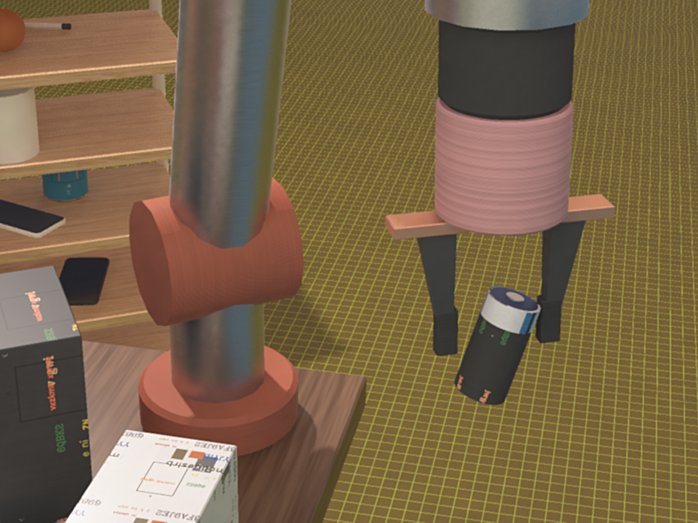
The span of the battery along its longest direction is 55 millimeters.
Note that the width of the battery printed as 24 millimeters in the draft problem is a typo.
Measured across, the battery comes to 25 millimeters.
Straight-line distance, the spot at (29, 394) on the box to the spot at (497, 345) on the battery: 364 millimeters.
